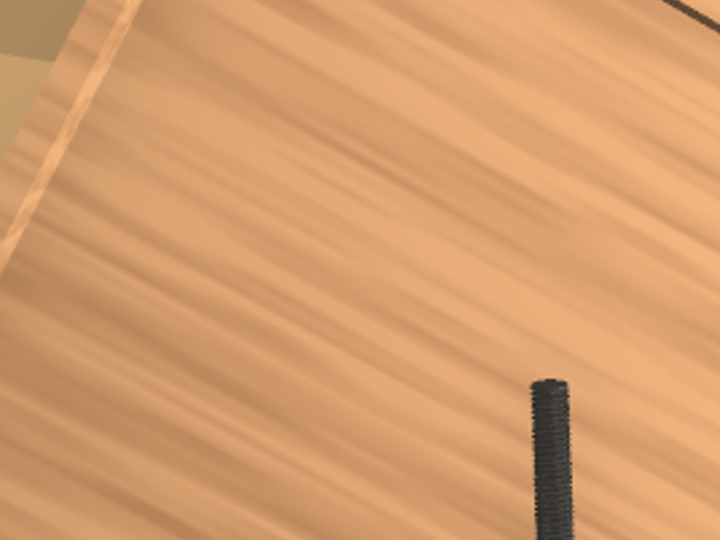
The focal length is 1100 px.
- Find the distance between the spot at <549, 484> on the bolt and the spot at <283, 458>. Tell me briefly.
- ~2.2 inches
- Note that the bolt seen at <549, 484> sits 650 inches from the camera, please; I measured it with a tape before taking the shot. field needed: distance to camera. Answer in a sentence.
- 650 inches can't be right. It looks like about 8.7 inches.
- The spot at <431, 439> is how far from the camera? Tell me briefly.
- Close to 9.1 inches.
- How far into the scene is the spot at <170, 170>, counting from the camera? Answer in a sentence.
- It's roughly 8.9 inches from the lens.
